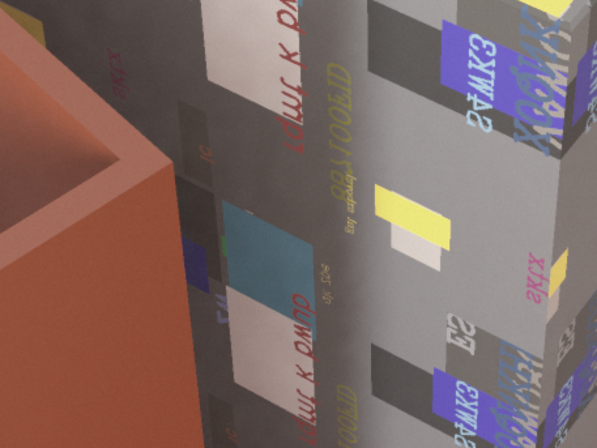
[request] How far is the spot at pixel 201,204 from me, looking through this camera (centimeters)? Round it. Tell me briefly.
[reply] The spot at pixel 201,204 sits about 41 centimetres away.
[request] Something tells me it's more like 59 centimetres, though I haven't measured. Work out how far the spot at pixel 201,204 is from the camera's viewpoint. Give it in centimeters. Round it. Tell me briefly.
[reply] 41 centimetres from the camera.
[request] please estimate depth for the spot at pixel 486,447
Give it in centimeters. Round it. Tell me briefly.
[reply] It's roughly 41 centimetres from the lens.
